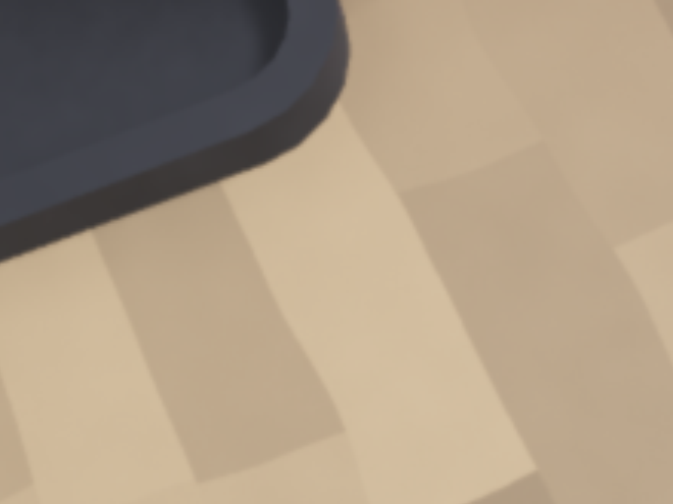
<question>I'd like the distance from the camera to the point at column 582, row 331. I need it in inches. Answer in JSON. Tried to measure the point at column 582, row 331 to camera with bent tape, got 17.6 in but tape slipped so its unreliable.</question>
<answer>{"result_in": 7.3}</answer>
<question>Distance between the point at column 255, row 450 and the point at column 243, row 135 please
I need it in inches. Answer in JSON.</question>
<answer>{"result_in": 2}</answer>
